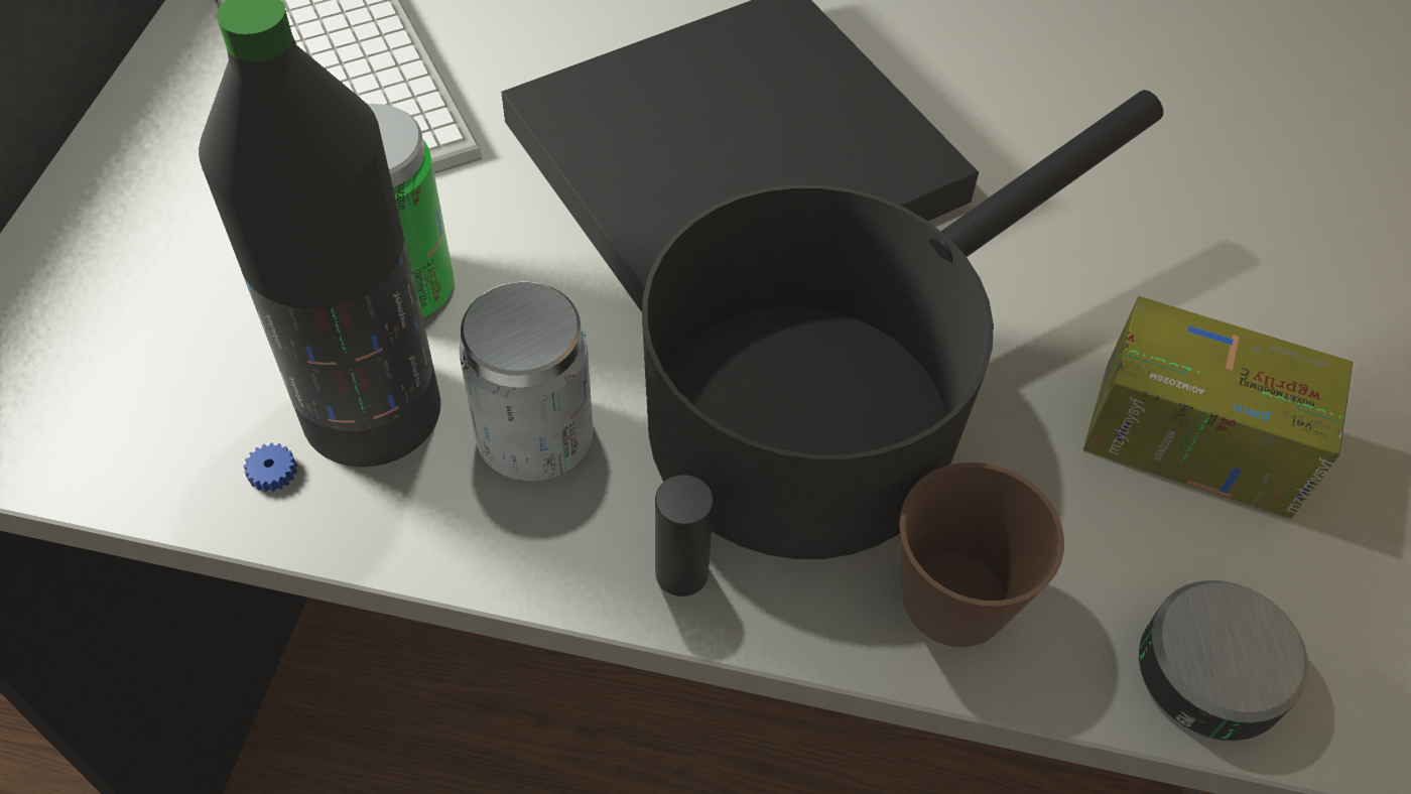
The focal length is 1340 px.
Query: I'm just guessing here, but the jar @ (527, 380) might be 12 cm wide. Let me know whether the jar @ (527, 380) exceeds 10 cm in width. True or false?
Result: false
